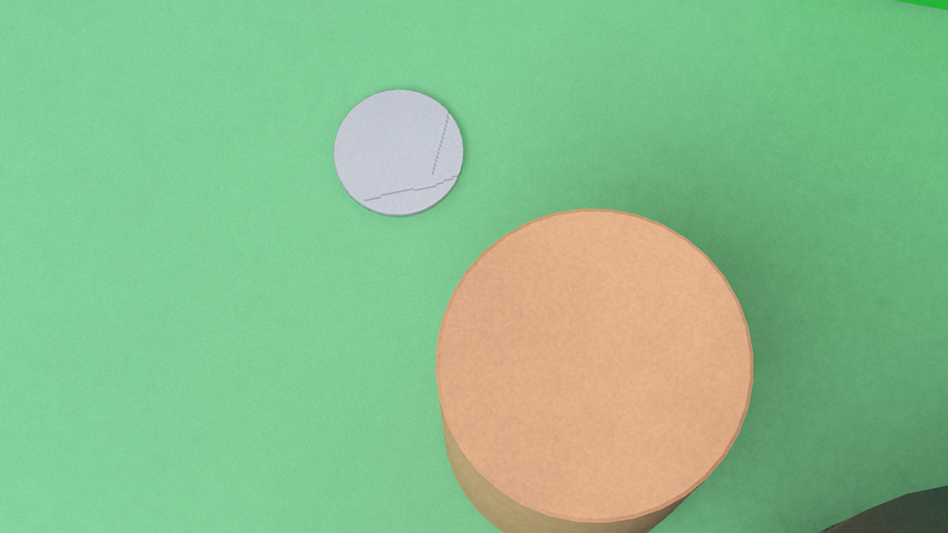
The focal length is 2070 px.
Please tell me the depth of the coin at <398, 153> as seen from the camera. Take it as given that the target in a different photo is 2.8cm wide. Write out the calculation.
Actual size ≈ 2.5 cm
Opposite edges: (333, 153), (464, 153)
Apparent size = 464 − 333 = 131 px
Distance = focal length × actual size ÷ apparent size = 2070 × 2.5 ÷ 131 = 39.5 cm
